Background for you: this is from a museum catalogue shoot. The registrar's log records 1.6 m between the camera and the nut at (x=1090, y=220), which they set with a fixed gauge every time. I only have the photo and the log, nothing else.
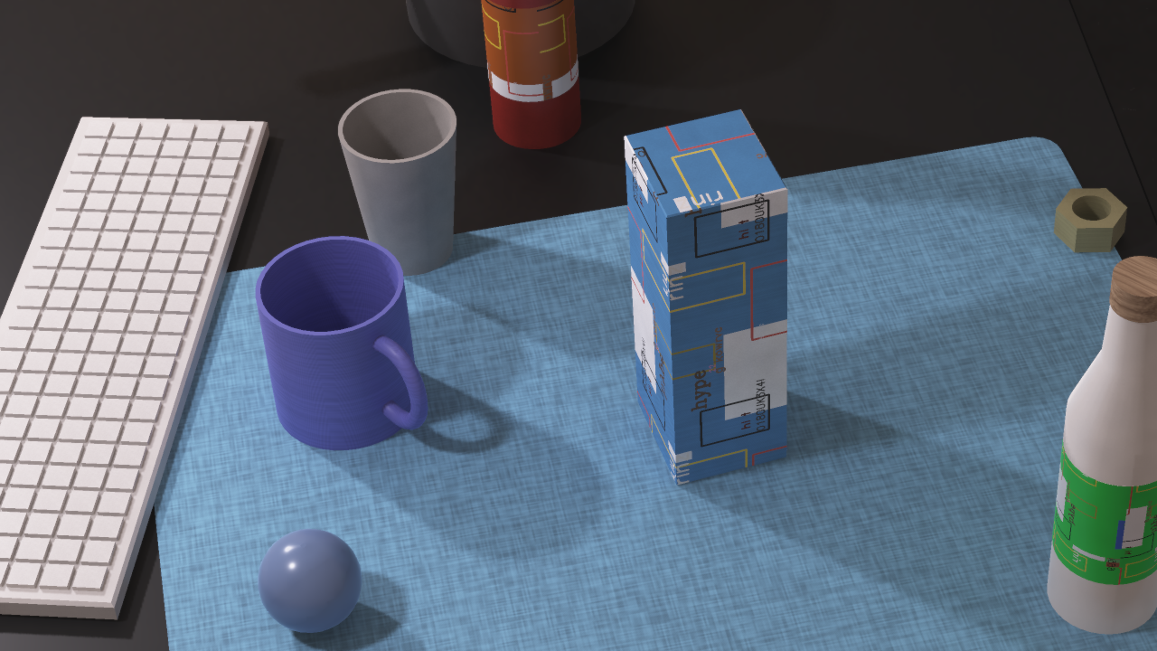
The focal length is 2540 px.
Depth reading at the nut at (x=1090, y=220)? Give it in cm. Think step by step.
Depth ≈ 160.0 cm (given)
No estimate is needed, so the answer is 160.0 cm.
